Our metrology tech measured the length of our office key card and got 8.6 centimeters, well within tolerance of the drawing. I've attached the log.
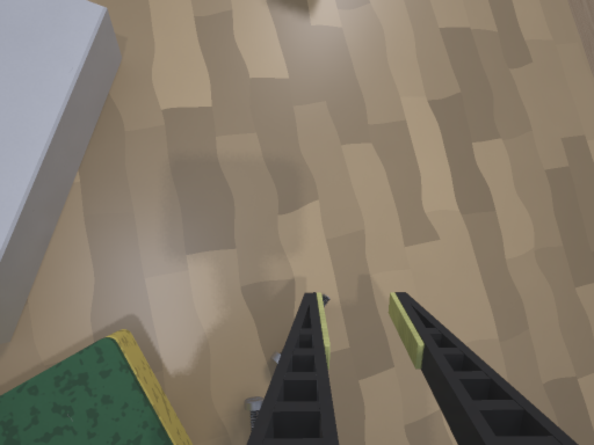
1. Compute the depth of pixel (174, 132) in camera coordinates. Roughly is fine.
16 centimeters
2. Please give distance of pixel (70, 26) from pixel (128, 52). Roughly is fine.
4 centimeters
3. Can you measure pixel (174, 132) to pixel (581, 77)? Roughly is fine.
23 centimeters
